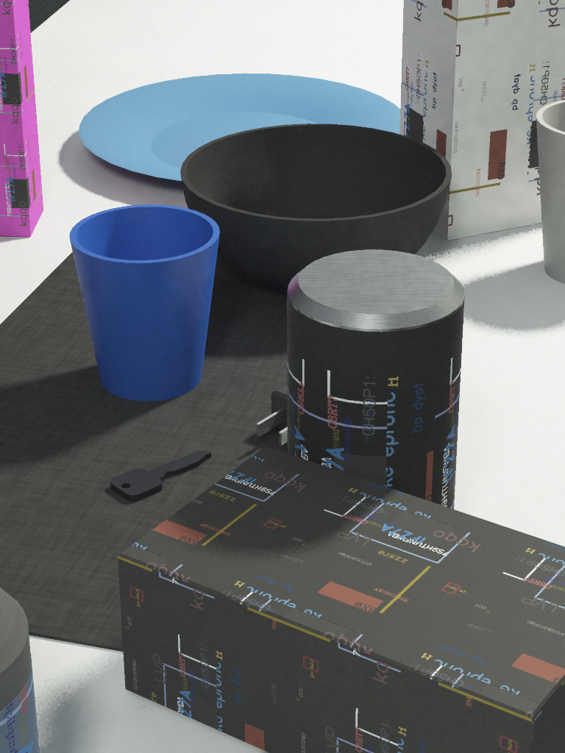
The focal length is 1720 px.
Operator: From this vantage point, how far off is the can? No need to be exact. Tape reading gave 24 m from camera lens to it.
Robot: That 24 m doesn't fit this picture. I'd estimate 24 inches.
